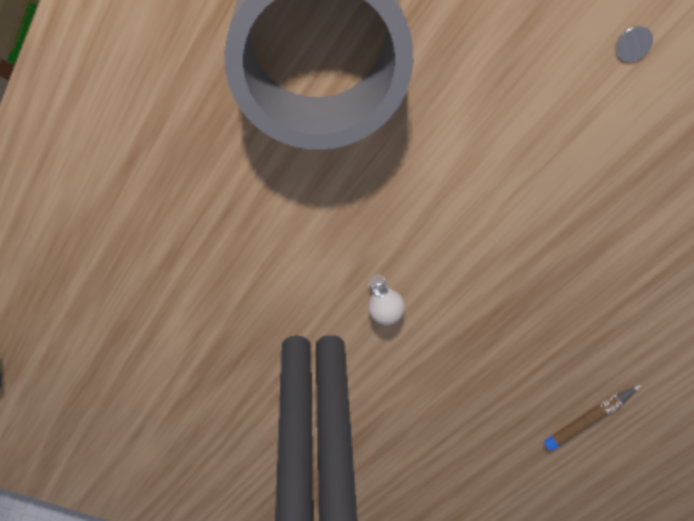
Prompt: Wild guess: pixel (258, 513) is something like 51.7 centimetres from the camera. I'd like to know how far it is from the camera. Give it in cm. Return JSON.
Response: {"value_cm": 65.6}

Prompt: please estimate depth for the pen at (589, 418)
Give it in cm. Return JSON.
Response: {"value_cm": 57}

